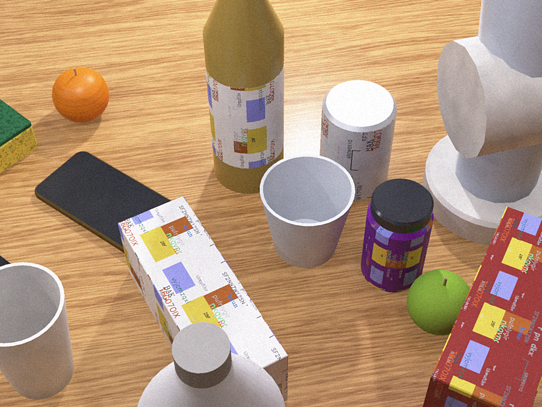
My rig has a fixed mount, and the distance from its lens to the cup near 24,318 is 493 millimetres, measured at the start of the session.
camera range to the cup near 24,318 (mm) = 493
